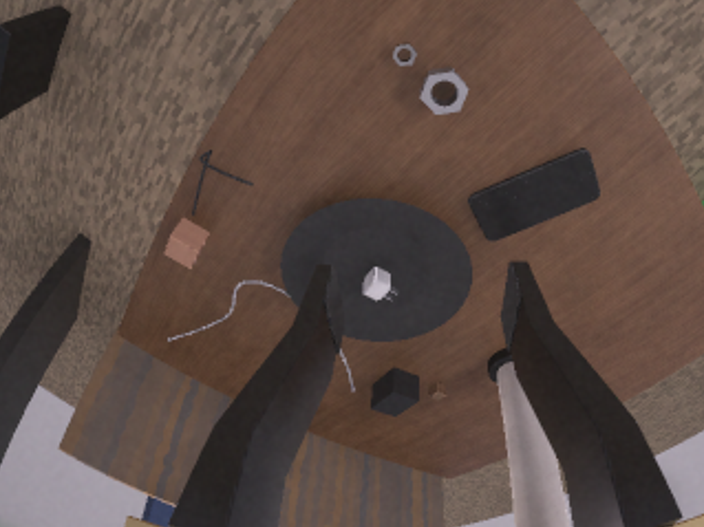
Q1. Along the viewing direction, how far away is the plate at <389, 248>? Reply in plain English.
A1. Maybe 0.47m.

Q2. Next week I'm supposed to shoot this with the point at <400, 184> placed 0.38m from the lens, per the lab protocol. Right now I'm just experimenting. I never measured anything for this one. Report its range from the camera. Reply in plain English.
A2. I'd say 0.418m.

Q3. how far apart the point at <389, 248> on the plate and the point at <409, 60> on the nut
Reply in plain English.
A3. That's roughly 0.219m.

